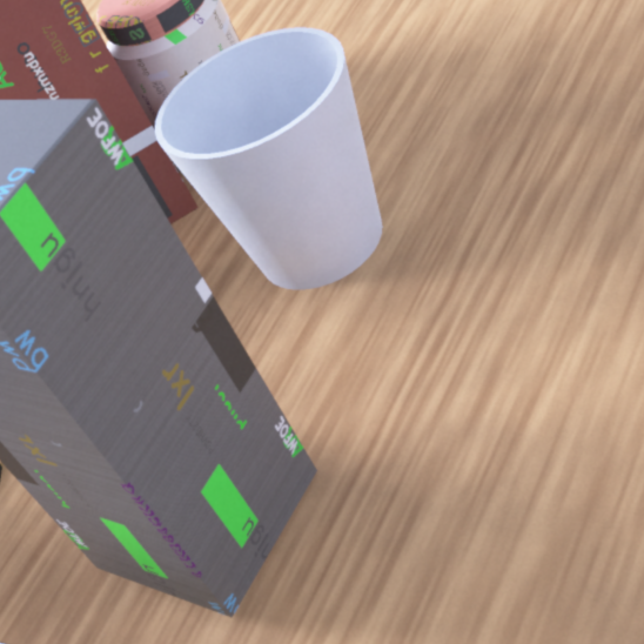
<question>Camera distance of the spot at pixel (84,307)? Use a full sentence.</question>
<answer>The distance between the lens and the spot at pixel (84,307) is 13 inches.</answer>
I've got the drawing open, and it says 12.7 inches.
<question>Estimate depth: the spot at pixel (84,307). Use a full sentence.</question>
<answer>The distance from the camera to the spot at pixel (84,307) is 12.7 inches.</answer>
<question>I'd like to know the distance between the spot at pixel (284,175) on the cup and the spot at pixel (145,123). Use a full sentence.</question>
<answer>Between the spot at pixel (284,175) on the cup and the spot at pixel (145,123), the distance is 5 inches.</answer>
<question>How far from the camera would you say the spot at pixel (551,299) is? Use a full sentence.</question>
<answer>The spot at pixel (551,299) is at a depth of 18 inches.</answer>
